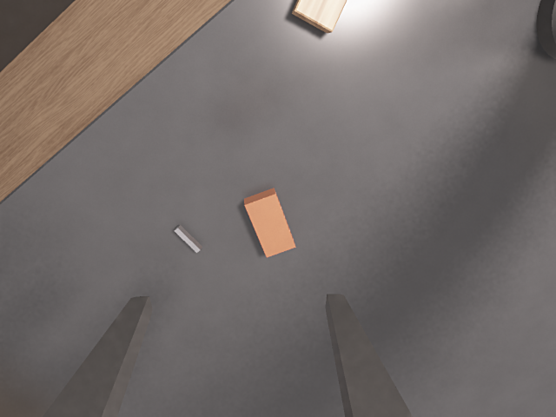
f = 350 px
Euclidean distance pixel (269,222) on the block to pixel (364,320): 0.188 m
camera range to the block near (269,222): 0.35 m
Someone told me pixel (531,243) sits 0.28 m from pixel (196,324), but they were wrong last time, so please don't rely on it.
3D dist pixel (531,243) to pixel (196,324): 0.402 m
